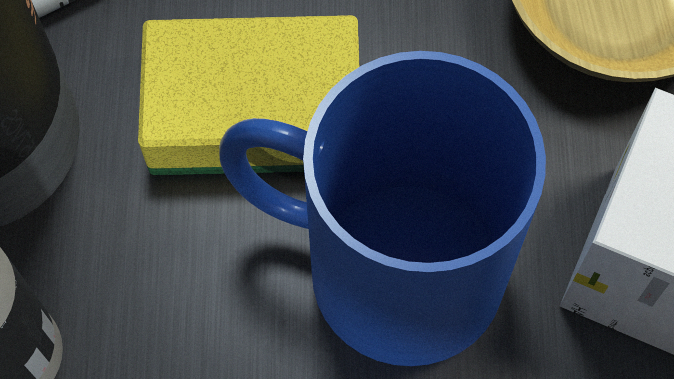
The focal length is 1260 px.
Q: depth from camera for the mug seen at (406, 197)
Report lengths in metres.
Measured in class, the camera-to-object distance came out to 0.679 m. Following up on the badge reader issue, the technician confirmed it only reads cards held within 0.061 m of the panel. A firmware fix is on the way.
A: 0.679 m
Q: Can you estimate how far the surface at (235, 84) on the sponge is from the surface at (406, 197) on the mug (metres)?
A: 0.11 m
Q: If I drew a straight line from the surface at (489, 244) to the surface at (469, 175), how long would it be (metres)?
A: 0.047 m
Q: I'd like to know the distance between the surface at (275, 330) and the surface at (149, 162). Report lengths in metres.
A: 0.112 m
